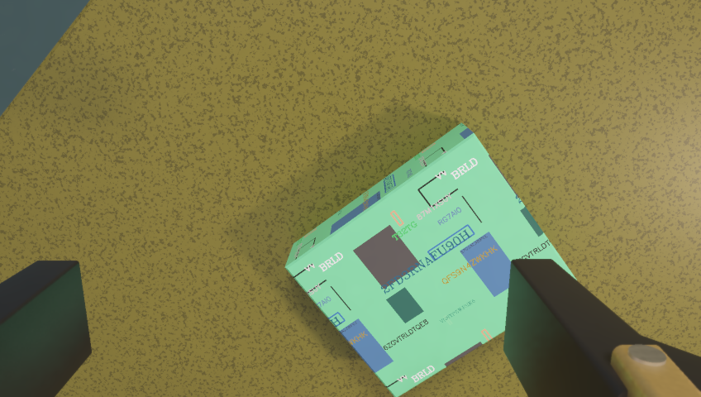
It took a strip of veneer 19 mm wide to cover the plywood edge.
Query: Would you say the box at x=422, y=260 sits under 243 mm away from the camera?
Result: yep
